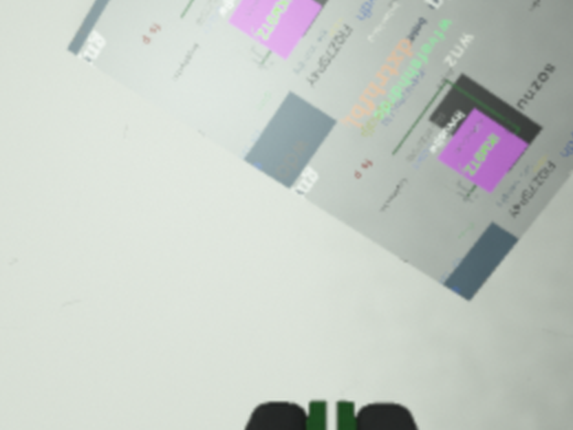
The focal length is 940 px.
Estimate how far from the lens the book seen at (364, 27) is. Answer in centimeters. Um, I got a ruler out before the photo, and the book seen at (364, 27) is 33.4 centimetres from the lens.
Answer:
33.4 centimetres
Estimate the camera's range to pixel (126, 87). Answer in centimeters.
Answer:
34.6 centimetres
